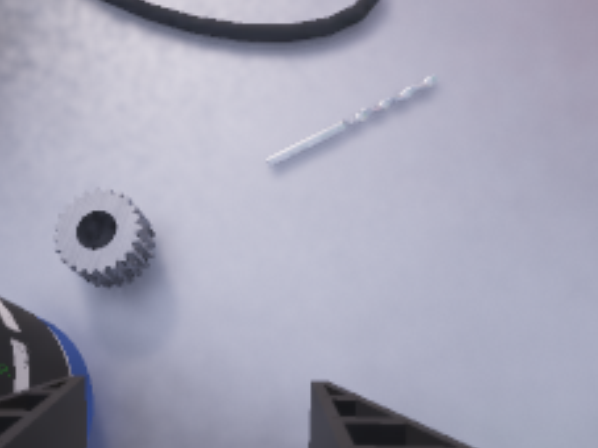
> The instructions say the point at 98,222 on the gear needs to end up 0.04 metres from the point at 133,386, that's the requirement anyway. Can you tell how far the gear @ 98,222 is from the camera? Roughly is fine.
About 0.21 metres from the camera.
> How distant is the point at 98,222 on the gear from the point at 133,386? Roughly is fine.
It's about 0.05 metres.
